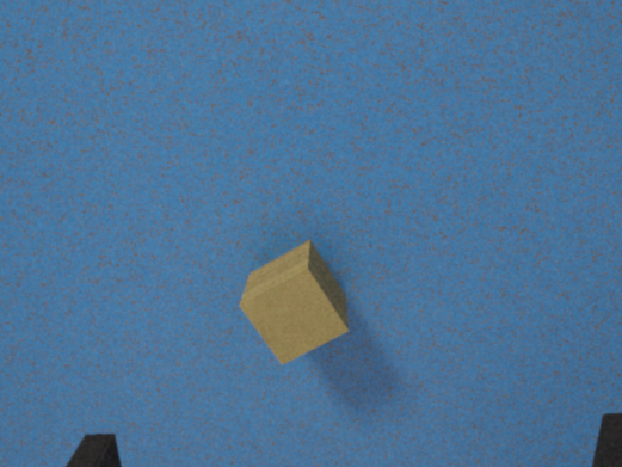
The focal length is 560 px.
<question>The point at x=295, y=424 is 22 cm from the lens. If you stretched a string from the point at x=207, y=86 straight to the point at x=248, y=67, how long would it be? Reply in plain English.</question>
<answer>It comes to 1.5 cm.</answer>
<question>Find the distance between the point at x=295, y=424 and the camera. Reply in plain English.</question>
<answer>The camera is 22 cm from the point at x=295, y=424.</answer>
